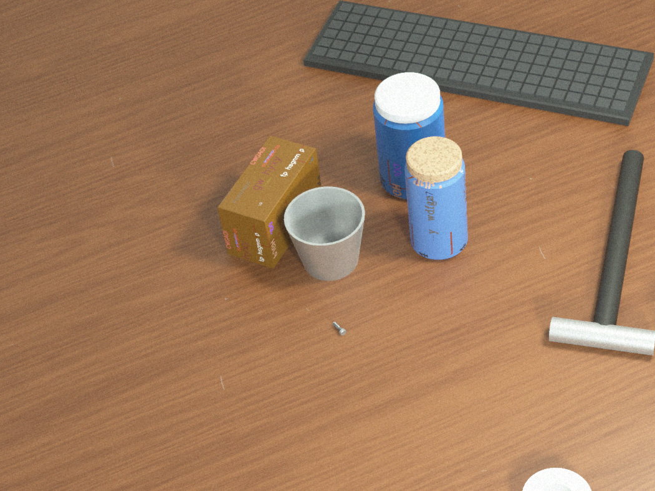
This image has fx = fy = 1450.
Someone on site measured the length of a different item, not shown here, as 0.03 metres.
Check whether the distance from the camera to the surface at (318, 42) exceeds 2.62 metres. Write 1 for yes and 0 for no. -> 0
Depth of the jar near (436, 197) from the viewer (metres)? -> The scene depth at the jar near (436, 197) is 1.6 metres.
